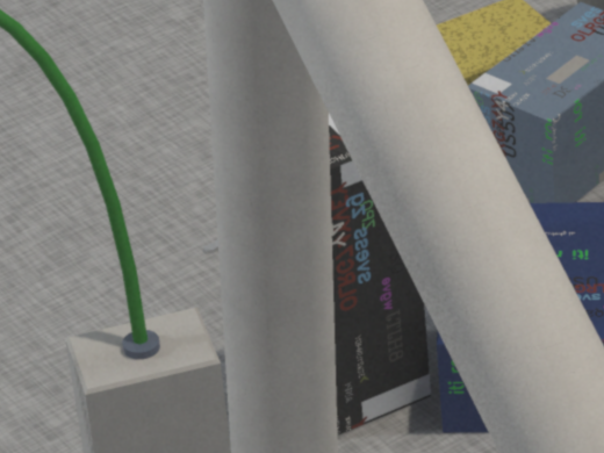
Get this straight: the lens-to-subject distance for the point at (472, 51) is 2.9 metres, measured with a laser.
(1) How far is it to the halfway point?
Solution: Going by the figure you gave, it's 1.45 metres.
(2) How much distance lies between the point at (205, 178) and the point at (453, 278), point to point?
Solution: I get 1.22 metres.
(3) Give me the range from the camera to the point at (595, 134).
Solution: The camera is 2.77 metres from the point at (595, 134).
